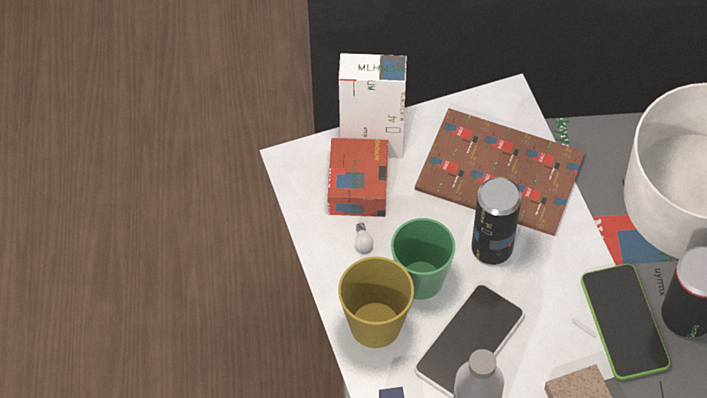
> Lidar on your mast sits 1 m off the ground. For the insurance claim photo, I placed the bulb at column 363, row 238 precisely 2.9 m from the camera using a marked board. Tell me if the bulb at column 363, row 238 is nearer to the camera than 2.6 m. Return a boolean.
false
